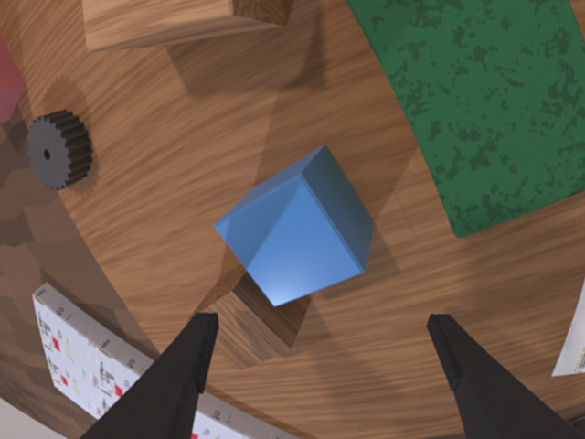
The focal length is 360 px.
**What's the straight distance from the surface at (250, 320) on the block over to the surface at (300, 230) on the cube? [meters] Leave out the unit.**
0.049

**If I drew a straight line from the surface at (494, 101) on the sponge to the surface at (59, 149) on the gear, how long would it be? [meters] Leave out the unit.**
0.188

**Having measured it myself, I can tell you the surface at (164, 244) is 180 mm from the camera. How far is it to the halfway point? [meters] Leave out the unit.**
0.09

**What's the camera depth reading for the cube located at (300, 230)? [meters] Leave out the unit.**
0.109

